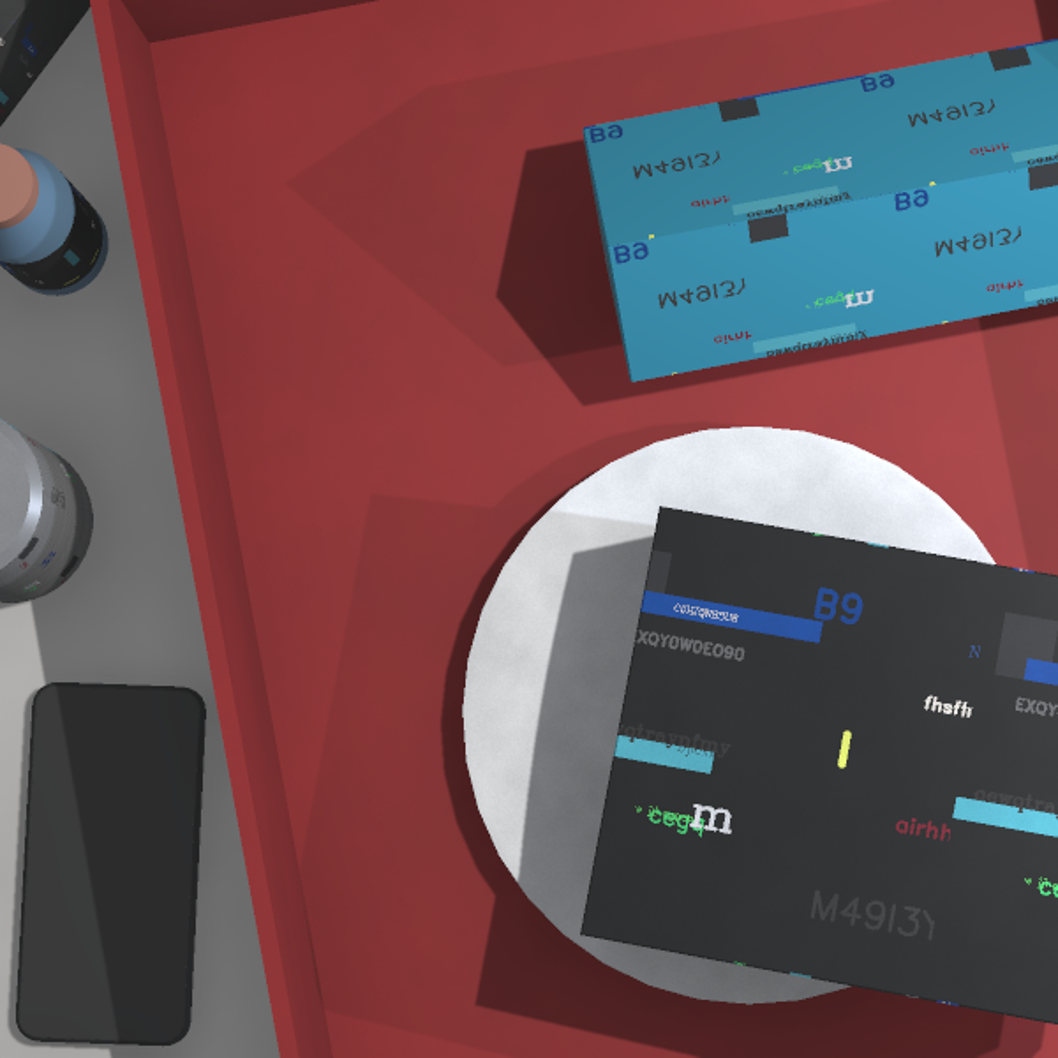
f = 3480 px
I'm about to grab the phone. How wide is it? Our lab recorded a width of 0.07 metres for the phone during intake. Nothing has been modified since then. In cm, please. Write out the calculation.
Physical size = 7.0 cm (given)
Answer: 7.0 cm
